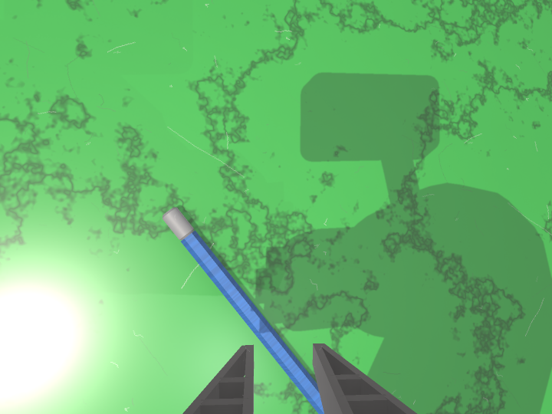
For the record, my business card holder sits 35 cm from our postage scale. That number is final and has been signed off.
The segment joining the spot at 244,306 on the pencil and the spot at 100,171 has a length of 9 cm.
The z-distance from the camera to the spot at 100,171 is 18 cm.
